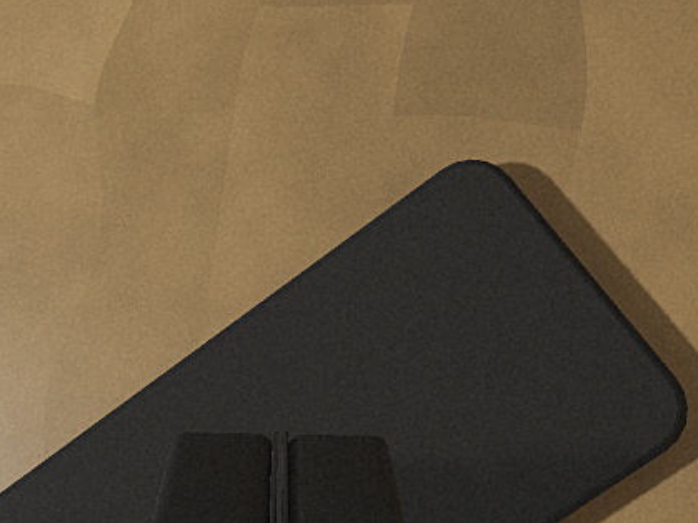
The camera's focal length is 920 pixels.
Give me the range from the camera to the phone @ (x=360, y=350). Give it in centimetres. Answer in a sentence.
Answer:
It's 20 centimeters away.
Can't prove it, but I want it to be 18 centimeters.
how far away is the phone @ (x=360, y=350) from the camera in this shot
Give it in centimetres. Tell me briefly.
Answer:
Estimated at 20 centimeters.
